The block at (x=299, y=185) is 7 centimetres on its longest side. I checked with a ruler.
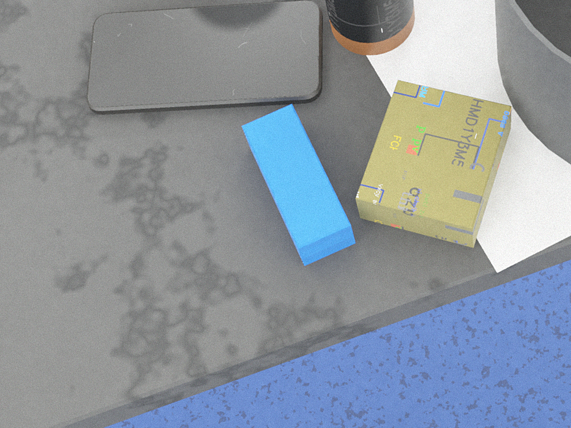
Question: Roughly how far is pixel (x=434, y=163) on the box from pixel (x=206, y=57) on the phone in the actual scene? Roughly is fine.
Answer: 13 centimetres.

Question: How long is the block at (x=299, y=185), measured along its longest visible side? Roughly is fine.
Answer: 7 centimetres.

